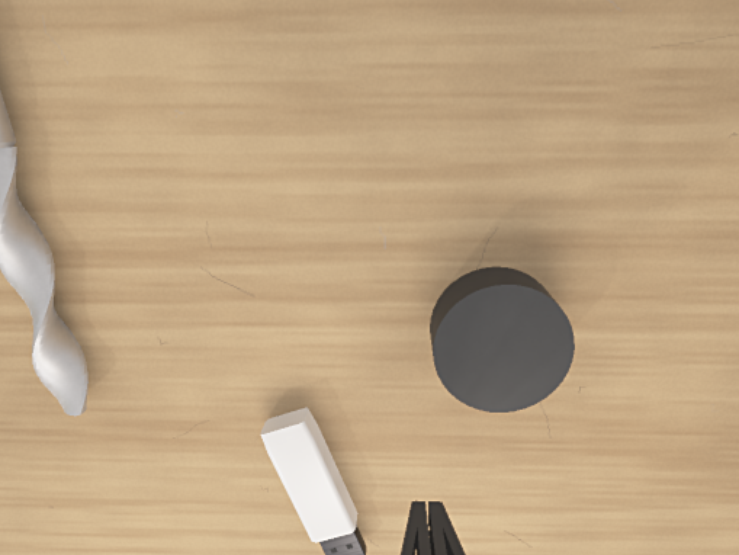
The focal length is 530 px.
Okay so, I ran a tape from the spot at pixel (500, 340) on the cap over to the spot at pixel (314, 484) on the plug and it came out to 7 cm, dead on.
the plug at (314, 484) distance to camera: 15.3 cm
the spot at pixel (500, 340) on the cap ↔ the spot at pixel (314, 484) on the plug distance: 7 cm
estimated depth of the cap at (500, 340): 12.9 cm
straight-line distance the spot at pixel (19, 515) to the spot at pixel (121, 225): 10.8 cm
